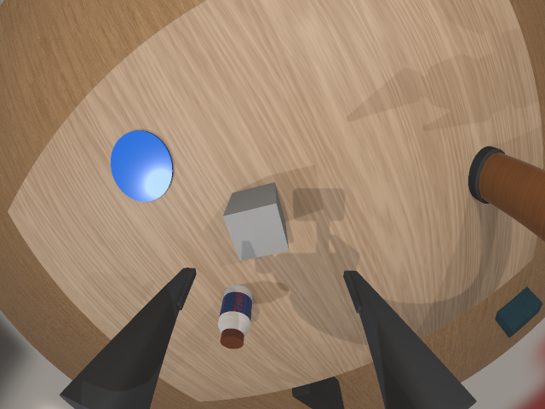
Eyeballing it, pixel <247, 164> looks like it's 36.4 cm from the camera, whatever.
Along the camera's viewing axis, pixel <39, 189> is 28.3 cm out.
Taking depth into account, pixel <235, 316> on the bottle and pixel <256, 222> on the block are 14.3 cm apart.
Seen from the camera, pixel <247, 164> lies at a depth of 27.8 cm.
